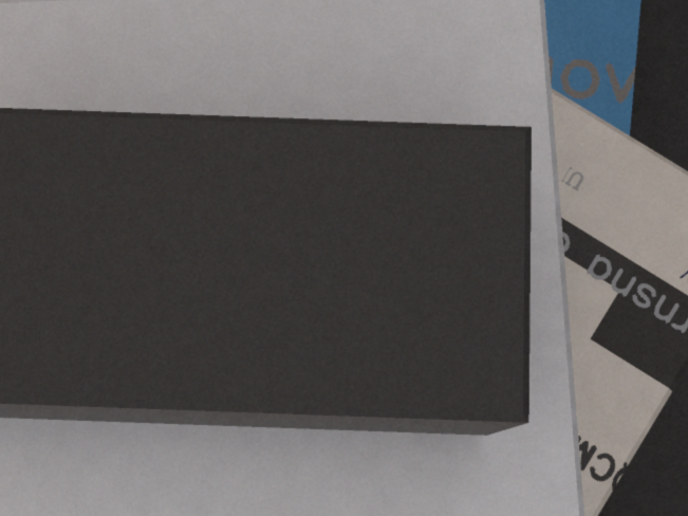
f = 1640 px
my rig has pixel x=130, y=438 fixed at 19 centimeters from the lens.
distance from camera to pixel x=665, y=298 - 22.9 centimeters.
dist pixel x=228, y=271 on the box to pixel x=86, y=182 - 1.7 centimeters.
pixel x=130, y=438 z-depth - 19 centimeters.
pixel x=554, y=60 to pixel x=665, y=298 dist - 7.8 centimeters.
